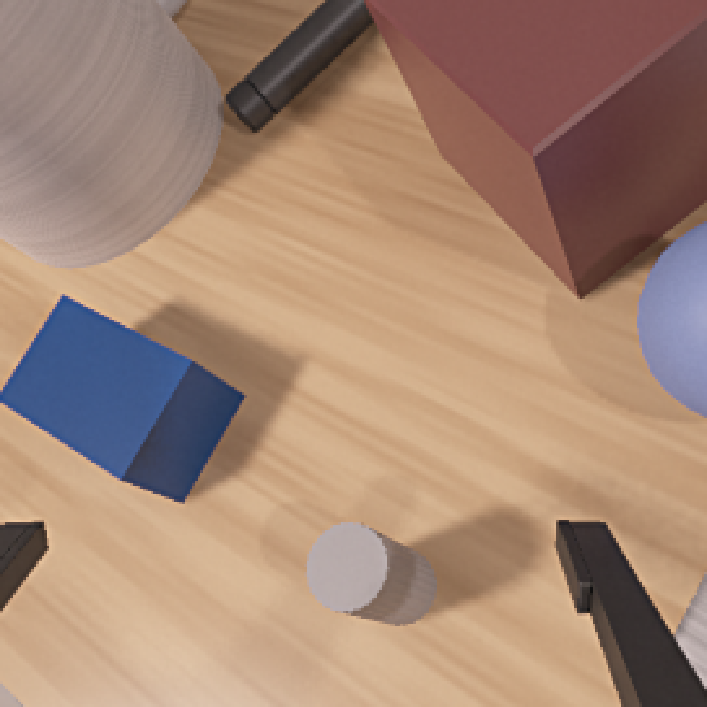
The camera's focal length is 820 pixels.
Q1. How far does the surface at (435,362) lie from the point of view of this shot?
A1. around 19.4 cm

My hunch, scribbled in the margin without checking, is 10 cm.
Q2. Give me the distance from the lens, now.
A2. around 19.4 cm

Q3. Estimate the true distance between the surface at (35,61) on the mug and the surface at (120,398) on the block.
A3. around 8 cm

